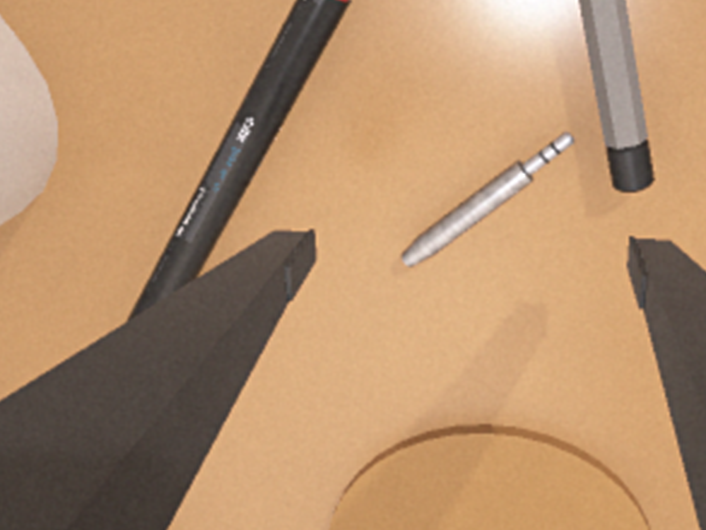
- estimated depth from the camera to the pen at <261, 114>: 0.177 m
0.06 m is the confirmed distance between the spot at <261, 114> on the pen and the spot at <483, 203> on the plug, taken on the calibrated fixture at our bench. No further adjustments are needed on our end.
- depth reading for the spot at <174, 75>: 0.204 m
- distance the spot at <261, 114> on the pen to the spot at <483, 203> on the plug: 0.06 m
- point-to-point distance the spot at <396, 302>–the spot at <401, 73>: 0.067 m
